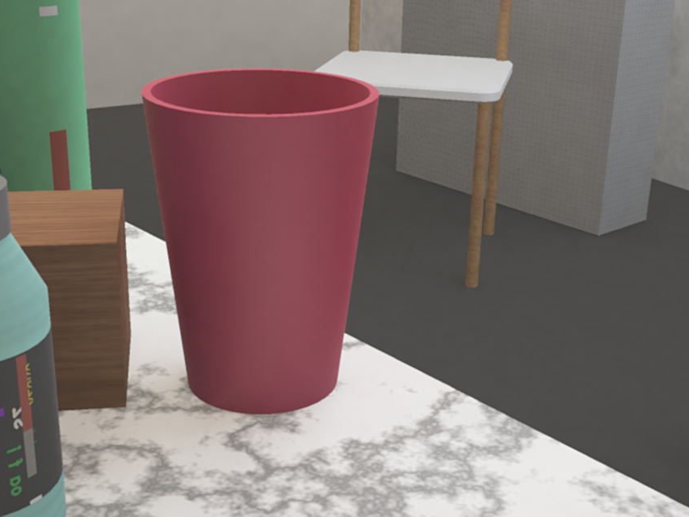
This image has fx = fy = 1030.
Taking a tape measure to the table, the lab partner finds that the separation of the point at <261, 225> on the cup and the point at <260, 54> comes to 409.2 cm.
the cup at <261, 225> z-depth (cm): 32.9
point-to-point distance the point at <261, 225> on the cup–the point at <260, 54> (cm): 409.2
